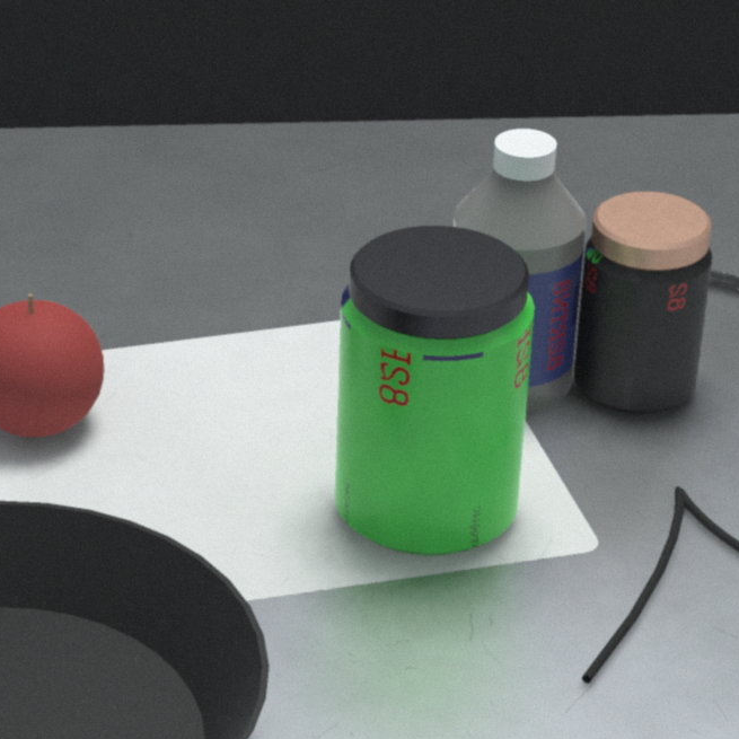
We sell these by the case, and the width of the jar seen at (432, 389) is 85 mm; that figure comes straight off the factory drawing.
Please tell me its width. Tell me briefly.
Using the given value, 85 mm.

